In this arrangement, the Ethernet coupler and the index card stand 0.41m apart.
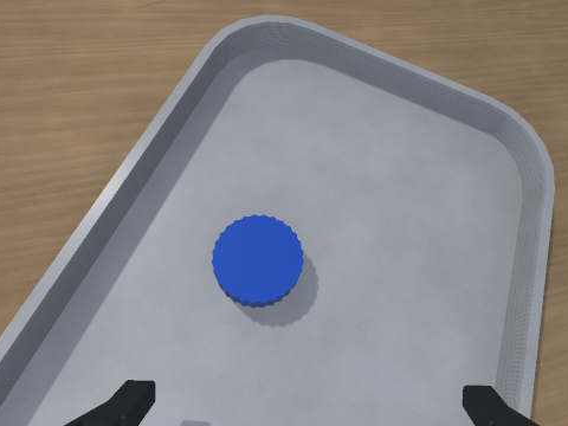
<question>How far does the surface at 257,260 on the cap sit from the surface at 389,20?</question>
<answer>0.198m</answer>
